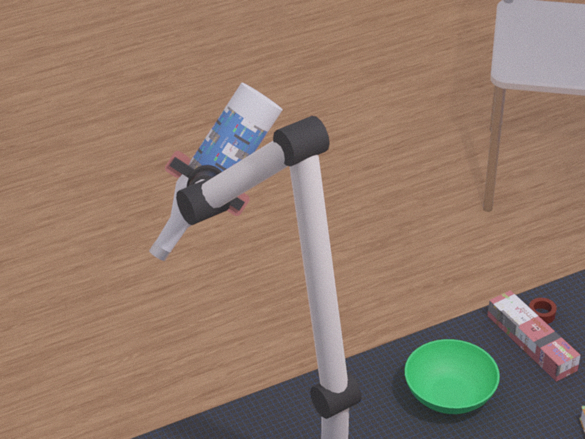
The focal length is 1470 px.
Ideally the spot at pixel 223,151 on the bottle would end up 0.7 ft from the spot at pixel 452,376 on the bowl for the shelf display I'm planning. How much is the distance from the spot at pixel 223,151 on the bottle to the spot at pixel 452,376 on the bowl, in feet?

Roughly 1.9 ft in a straight line.

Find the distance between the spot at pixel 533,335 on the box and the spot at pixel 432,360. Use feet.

The distance is about 0.6 ft.

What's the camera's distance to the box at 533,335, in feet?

I'd estimate 8.2 ft.

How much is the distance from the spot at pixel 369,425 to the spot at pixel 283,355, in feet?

Roughly 4.5 ft in a straight line.

